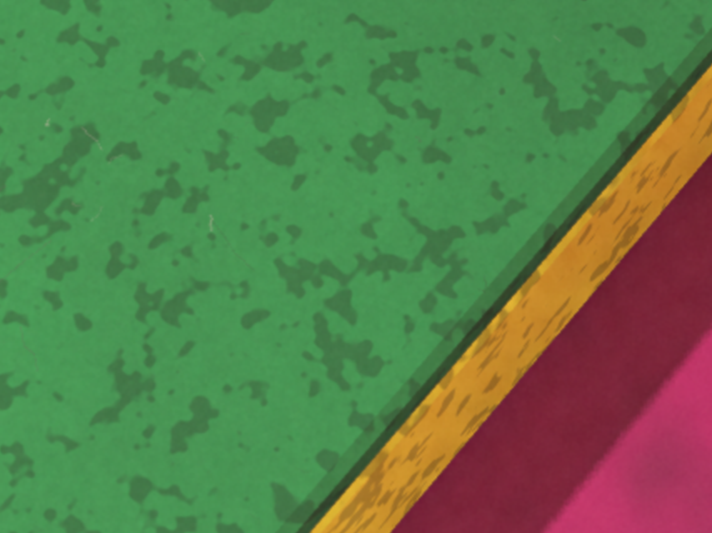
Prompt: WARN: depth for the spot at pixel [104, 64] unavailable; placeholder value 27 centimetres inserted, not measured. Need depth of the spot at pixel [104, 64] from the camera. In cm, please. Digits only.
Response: 23.9

